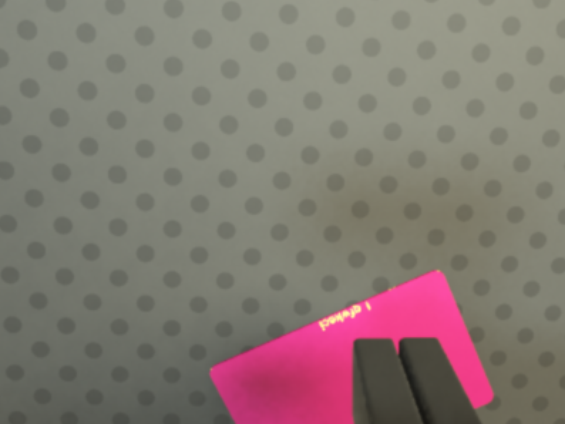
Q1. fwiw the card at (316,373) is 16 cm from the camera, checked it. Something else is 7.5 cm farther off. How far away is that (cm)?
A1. 23.5

